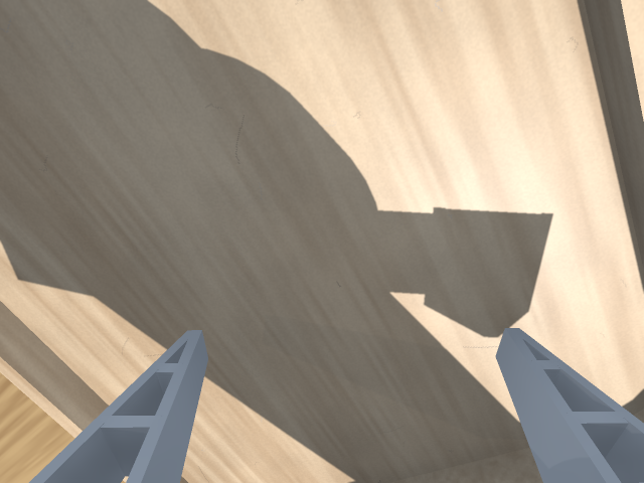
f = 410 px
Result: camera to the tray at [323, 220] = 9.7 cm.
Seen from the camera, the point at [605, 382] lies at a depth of 11.4 cm.
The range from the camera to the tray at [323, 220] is 9.7 cm.
